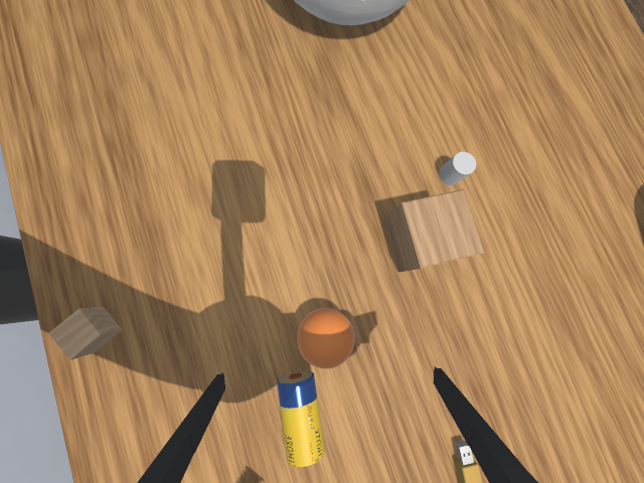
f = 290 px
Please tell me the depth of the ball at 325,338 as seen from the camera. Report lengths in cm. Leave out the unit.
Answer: 17.9
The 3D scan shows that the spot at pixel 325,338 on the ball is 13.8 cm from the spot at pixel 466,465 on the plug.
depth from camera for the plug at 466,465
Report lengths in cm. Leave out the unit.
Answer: 19.8
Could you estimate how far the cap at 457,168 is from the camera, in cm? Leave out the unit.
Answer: 22
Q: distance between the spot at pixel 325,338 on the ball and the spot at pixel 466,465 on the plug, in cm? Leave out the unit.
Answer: 13.8
